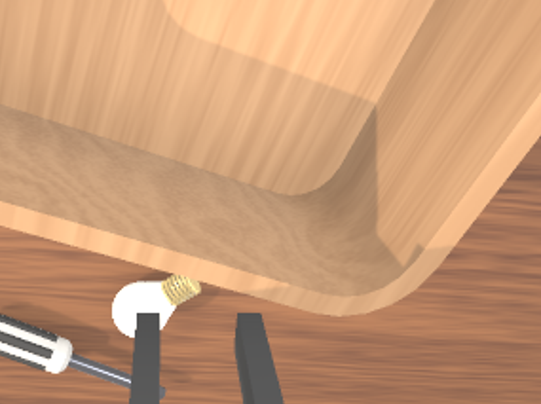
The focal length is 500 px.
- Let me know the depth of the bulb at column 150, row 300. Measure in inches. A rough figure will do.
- Maybe 9 inches.
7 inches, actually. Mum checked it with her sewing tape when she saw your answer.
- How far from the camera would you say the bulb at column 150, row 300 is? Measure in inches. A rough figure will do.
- Depth: 7 inches.
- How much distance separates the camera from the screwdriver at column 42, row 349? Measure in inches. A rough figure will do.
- 7 inches.
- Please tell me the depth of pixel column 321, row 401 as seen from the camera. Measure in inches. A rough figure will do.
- 10 inches from the camera.
